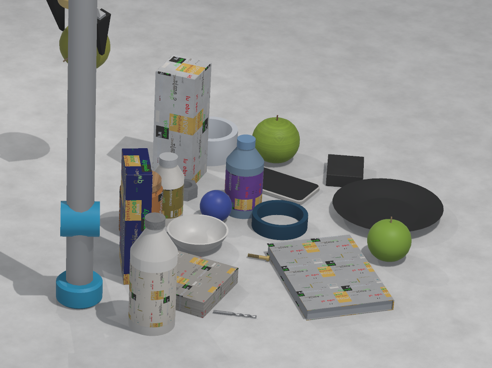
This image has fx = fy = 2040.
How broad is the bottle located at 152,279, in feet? ~0.2 ft
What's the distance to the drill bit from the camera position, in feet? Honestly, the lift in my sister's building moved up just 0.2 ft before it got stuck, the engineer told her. ~10.1 ft
